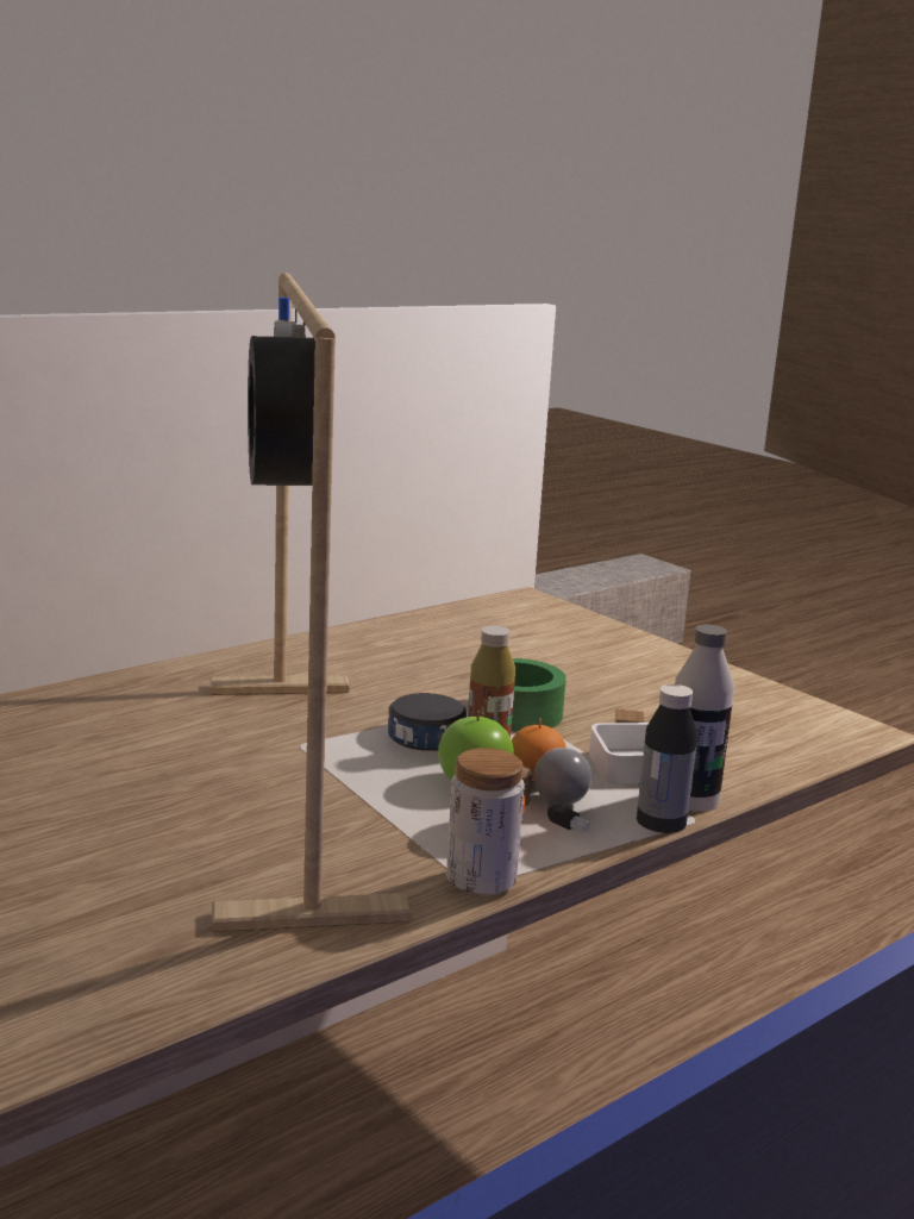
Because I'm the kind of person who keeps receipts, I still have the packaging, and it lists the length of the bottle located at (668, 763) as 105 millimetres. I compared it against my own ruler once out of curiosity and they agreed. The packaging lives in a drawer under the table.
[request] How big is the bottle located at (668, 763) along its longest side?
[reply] It's 105 millimetres, as stated.
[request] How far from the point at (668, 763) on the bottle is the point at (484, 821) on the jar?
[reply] 165 millimetres
